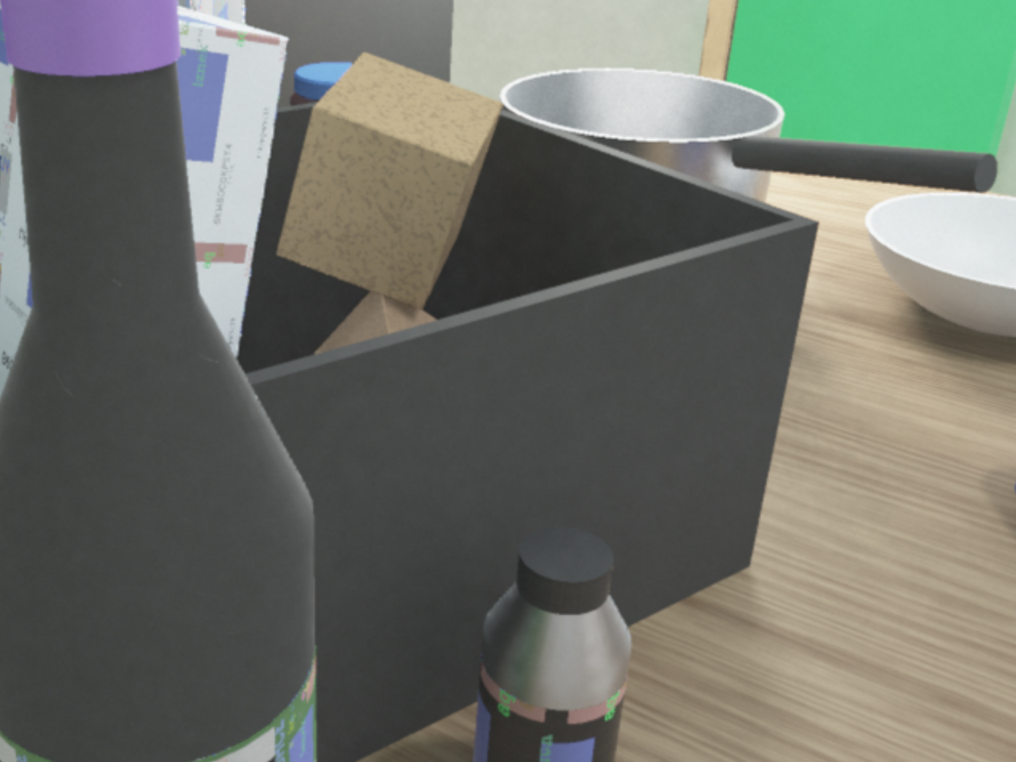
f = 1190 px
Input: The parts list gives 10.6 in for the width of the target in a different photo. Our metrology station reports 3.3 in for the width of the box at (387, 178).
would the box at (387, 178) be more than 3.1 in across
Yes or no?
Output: yes
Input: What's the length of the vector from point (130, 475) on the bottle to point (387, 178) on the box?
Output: 13.7 in
